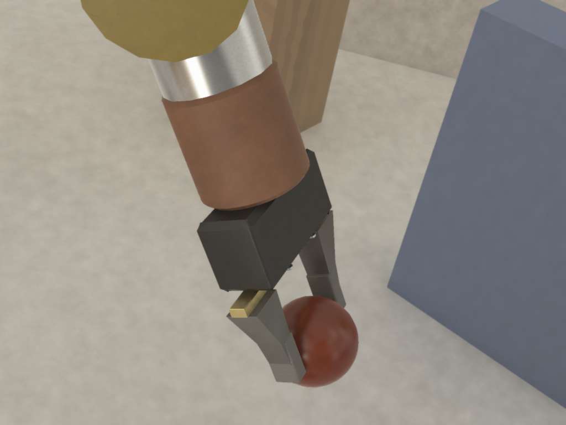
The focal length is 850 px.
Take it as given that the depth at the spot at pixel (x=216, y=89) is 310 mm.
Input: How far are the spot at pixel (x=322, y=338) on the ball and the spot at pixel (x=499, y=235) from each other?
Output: Approximately 1297 mm
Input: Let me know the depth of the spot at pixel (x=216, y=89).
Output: 310 mm
